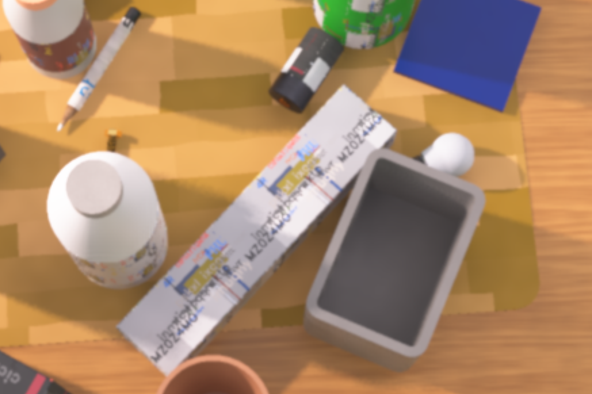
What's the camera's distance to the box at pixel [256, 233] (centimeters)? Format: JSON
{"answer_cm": 93.8}

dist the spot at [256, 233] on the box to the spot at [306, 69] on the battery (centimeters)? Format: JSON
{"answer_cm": 11.2}

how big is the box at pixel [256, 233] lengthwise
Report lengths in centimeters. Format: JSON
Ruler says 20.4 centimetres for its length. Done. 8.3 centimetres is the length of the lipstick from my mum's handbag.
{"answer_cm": 20.4}

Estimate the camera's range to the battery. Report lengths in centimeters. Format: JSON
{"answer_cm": 97.2}

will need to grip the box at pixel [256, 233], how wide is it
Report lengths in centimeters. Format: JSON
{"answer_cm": 4.6}

